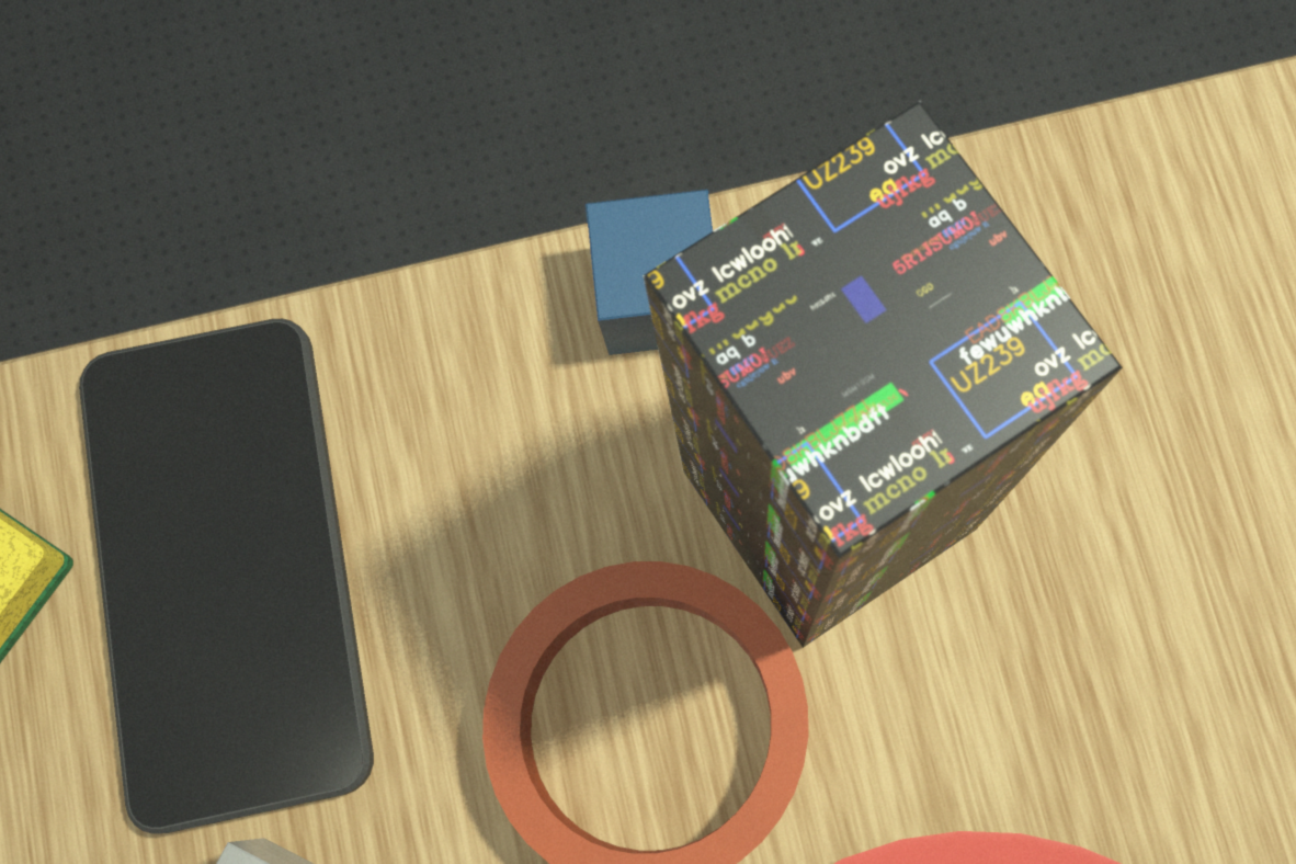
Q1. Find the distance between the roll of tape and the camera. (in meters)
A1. 0.446 m

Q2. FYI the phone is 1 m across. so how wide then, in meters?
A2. Roughly 0.077 m. The 1 m figure must have the wrong number or unit.

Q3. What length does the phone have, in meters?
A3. 0.157 m

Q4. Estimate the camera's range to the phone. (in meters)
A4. 0.466 m

